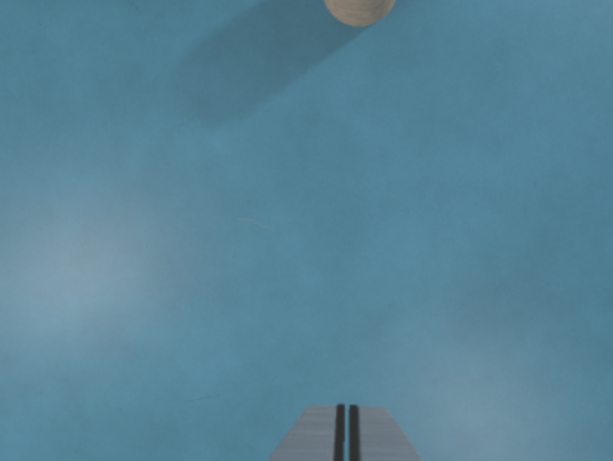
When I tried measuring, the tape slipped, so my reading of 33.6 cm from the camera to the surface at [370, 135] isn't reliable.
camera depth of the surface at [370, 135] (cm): 25.3
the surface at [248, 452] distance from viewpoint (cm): 28.3
